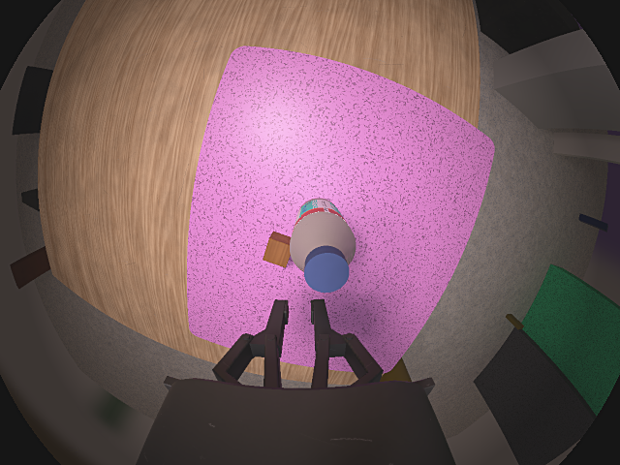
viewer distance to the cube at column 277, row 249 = 26.1 cm
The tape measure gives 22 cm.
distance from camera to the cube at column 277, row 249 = 22 cm
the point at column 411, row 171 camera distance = 22.1 cm
